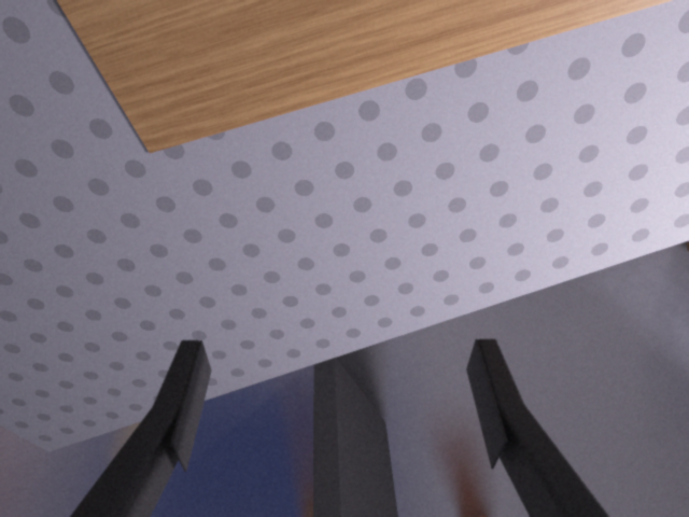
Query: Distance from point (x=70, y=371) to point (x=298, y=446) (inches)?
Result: about 62.2 in
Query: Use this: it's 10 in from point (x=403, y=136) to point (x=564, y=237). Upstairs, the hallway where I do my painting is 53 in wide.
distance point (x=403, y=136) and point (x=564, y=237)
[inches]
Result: 10 in
